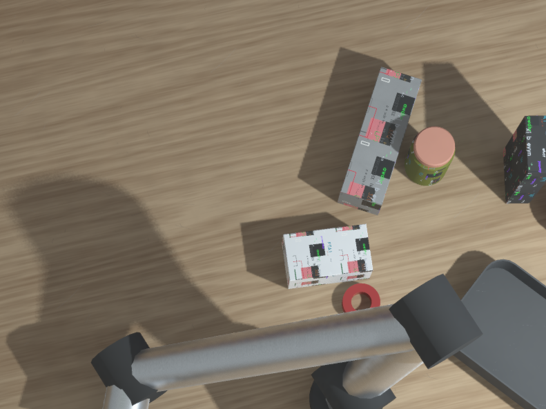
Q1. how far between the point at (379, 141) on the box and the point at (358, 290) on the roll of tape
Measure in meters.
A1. As the crow flies, the point at (379, 141) on the box to the point at (358, 290) on the roll of tape is 0.23 m.

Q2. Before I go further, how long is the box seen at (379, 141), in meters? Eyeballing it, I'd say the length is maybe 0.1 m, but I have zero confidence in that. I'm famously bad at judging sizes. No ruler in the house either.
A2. The overall length of the box seen at (379, 141) works out to 0.22 m.

